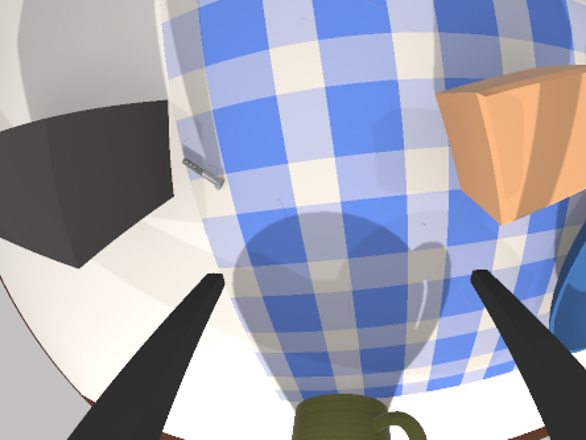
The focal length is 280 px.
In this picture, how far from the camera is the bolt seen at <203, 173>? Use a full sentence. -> The camera depth at the bolt seen at <203, 173> is 109 mm.
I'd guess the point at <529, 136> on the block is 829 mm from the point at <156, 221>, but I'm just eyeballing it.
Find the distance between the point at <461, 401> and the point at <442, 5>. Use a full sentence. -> Measured in 3D, the distance from the point at <461, 401> to the point at <442, 5> is 255 mm.
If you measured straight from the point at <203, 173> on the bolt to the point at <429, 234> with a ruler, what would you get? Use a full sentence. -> From the point at <203, 173> on the bolt to the point at <429, 234> it is 97 mm.
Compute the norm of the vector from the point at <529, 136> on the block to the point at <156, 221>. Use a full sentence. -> Between the point at <529, 136> on the block and the point at <156, 221>, the distance is 152 mm.
